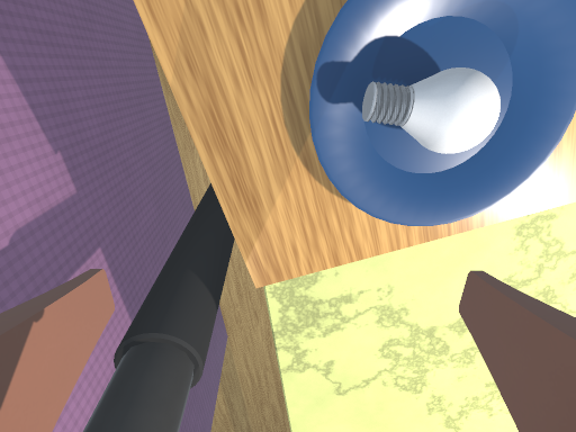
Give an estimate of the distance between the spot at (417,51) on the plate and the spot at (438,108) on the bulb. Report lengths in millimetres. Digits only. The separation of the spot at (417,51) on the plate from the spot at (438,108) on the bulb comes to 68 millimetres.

68

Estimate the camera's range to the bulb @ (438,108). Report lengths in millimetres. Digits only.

222

